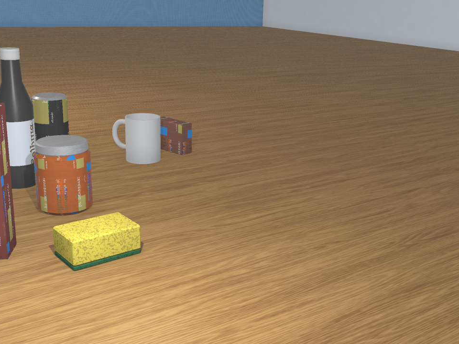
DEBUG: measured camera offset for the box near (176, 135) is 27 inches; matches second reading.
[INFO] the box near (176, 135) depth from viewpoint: 27 inches
